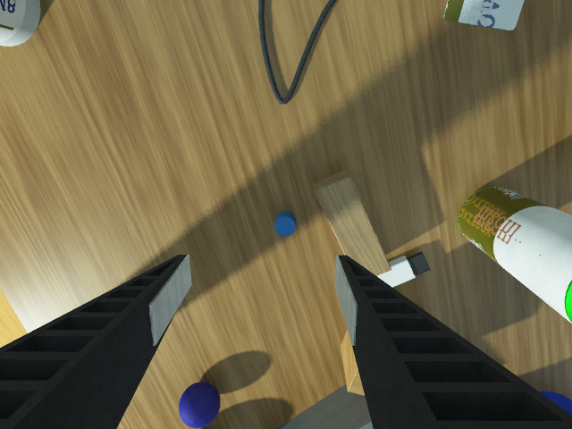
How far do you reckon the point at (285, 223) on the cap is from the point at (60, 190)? The distance is about 0.211 m.
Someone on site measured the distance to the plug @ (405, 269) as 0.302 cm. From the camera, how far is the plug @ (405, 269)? That 0.302 cm doesn't fit this picture. I'd estimate 0.302 m.
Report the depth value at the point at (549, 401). 0.055 m or so.
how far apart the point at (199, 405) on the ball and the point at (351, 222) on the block Straight line: 0.24 m.
